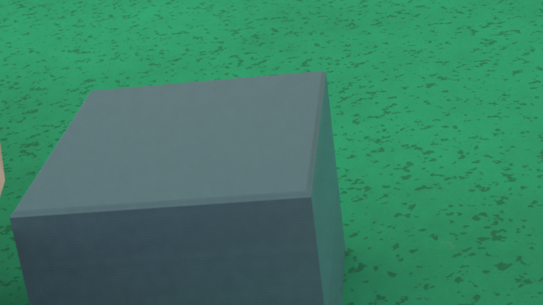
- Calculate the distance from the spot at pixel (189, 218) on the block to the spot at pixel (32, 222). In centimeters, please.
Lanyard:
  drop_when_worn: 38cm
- Just about 2.9cm.
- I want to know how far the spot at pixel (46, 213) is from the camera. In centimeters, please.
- Somewhere near 20.5cm.
